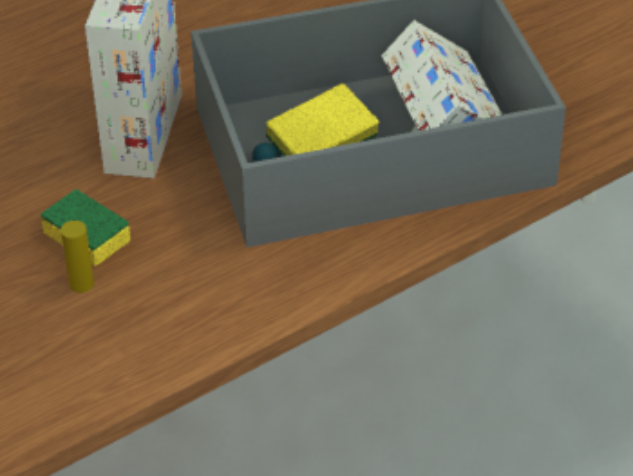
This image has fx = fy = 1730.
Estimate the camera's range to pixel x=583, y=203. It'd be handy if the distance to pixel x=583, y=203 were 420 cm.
320 cm
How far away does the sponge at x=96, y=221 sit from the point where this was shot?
198 cm
